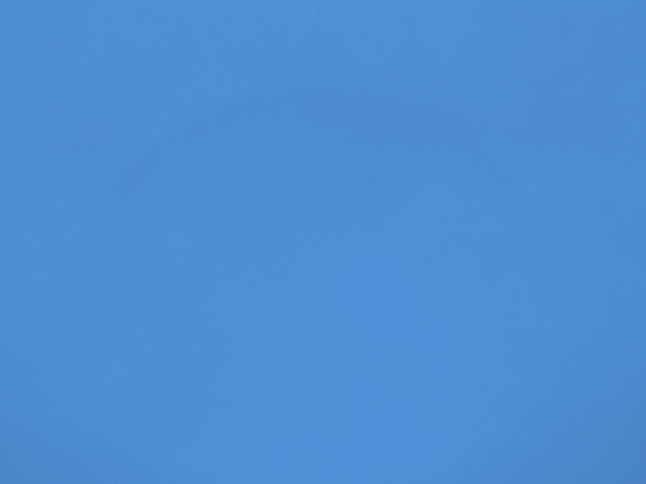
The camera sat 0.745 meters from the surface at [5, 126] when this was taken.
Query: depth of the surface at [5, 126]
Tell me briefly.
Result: I'll go with the given 0.745 meters.
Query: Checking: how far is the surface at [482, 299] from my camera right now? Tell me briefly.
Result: 0.732 meters from the camera.
